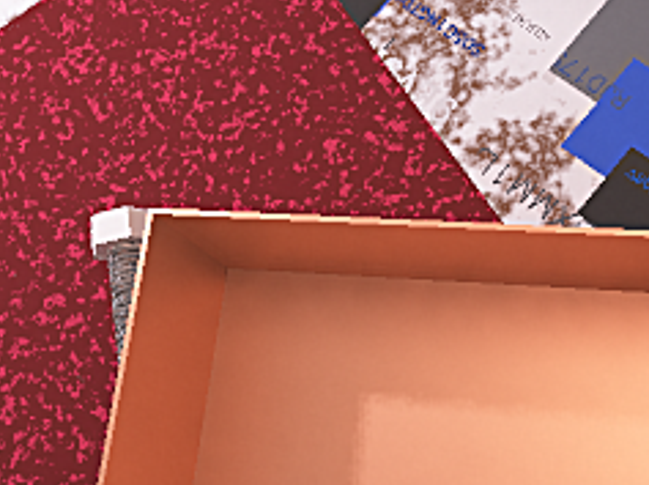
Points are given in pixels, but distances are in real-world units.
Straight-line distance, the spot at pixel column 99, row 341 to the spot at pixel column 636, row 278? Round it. 0.26 m
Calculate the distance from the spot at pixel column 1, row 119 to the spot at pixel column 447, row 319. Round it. 0.27 m
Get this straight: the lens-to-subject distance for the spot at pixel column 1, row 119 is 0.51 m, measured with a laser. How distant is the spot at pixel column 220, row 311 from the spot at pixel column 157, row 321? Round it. 0.06 m
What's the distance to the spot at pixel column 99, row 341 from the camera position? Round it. 0.46 m
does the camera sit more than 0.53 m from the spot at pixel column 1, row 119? No
